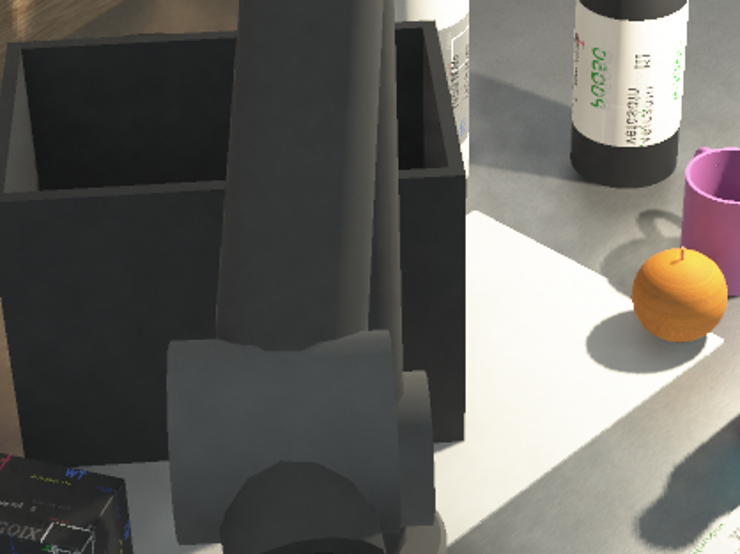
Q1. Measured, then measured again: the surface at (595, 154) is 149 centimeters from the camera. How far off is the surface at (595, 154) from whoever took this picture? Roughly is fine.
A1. 149 centimeters.

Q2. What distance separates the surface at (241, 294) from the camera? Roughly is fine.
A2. 86 centimeters.

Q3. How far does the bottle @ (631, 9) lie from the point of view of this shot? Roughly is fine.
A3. 141 centimeters.

